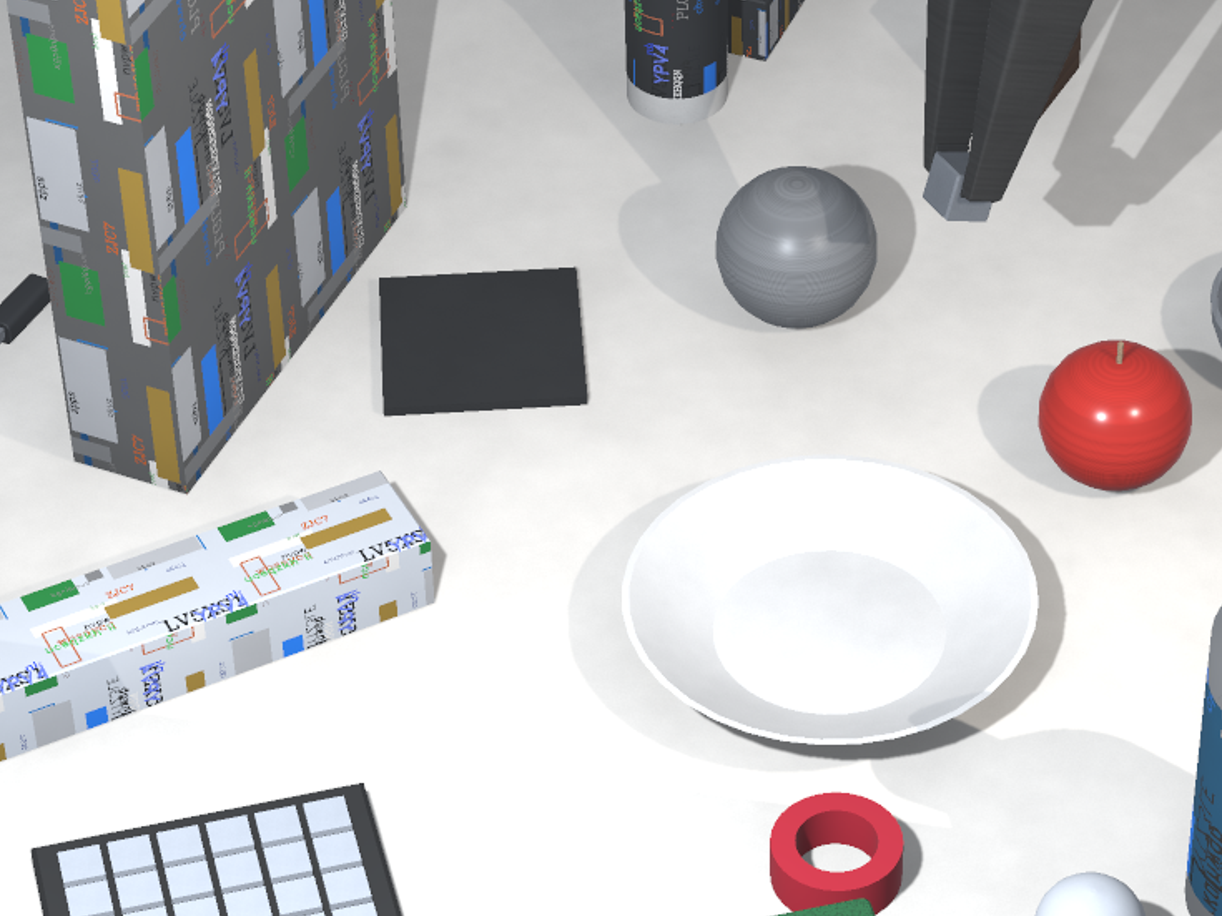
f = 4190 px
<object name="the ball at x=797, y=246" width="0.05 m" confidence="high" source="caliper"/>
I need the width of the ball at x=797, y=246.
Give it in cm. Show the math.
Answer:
Actual size ≈ 5.0 cm (as stated)
Answer: 5.0 cm
